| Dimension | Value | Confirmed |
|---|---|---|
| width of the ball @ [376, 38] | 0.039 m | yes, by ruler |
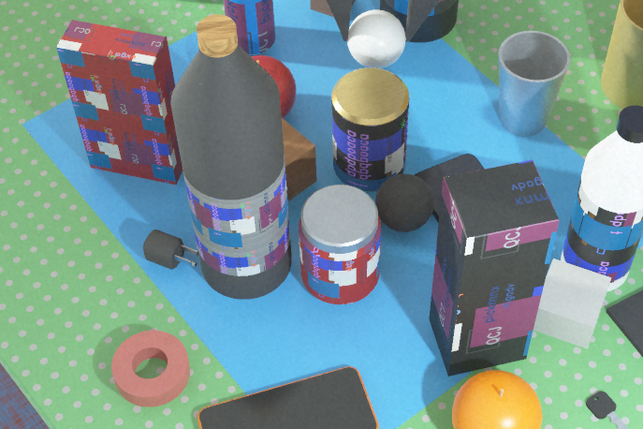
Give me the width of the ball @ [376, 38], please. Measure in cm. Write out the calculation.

Real size = 3.9 cm (as stated)
Answer: 3.9 cm
